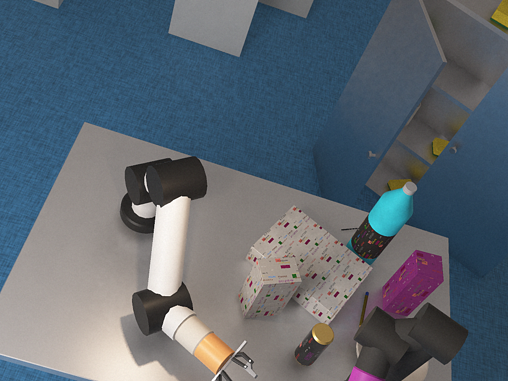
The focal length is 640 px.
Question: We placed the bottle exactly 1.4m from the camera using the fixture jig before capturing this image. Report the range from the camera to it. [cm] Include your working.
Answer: Distance: about 140.0 cm (your figure)
So the depth is 140.0 cm.
